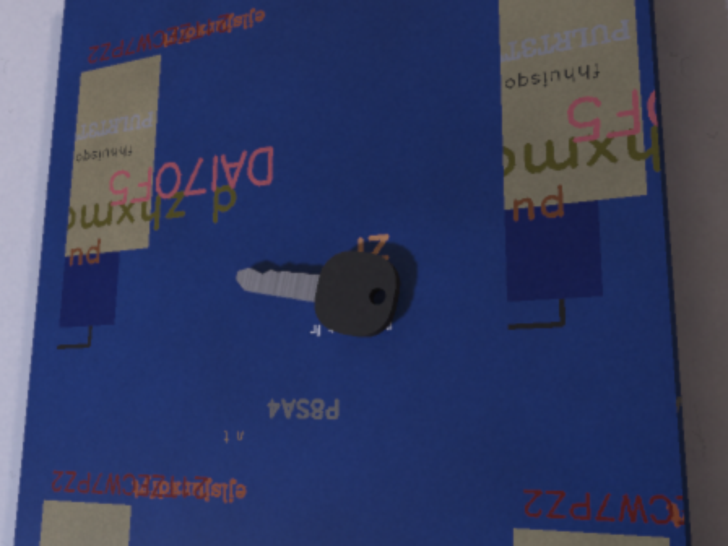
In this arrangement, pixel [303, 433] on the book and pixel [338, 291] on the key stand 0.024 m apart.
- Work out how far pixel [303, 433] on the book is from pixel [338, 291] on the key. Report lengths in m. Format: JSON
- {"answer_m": 0.024}
